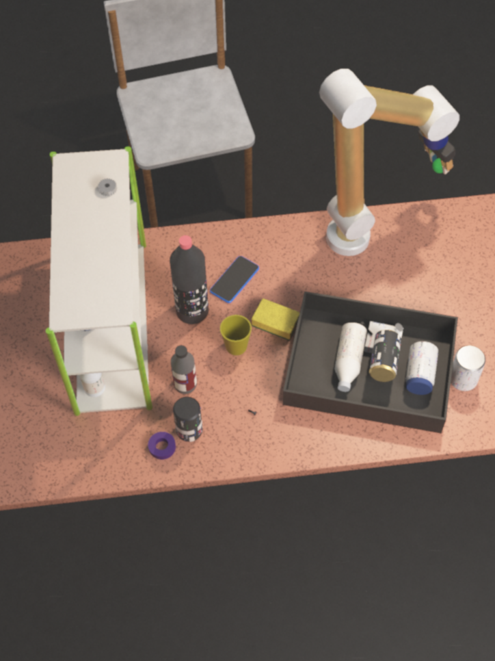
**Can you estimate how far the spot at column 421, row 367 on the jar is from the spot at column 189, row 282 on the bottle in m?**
approximately 0.61 m

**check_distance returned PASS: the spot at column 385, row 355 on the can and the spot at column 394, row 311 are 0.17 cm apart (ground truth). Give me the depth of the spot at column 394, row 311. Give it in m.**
approximately 2.6 m

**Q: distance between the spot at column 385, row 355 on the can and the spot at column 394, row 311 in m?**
I think there's been a mix-up: it looks like 0.17 m, not 0.17 cm.

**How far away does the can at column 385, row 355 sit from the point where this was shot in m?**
approximately 2.48 m

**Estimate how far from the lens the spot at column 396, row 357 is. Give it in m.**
approximately 2.49 m

